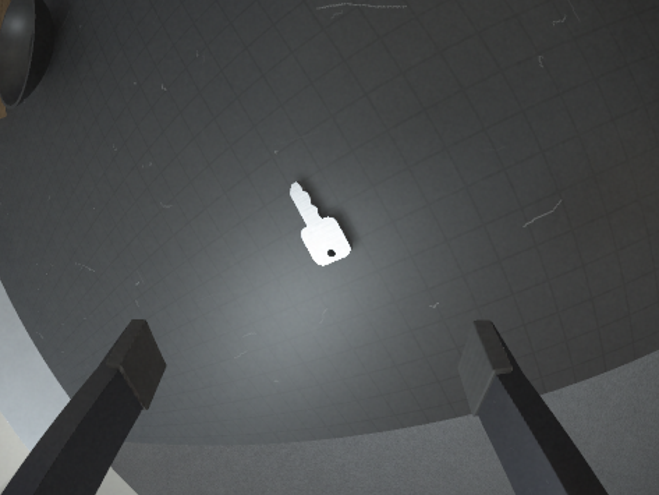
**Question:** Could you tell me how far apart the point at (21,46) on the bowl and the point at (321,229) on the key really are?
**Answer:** approx. 31.1 centimetres

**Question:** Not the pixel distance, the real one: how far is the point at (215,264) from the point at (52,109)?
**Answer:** approx. 19.5 centimetres

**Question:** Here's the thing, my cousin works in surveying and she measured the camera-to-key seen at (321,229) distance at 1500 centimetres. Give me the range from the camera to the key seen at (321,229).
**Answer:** 1500 centimetres can't be right. It looks like about 14.8 centimetres.

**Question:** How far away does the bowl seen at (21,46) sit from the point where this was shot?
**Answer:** approx. 18.1 centimetres

